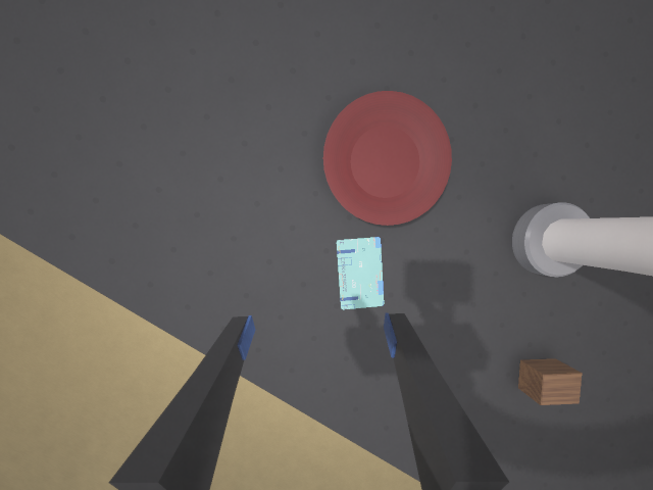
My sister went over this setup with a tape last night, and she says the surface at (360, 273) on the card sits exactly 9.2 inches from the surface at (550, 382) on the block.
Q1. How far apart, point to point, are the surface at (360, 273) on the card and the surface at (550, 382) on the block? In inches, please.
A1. 9.2

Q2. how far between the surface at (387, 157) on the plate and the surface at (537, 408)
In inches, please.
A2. 13.8

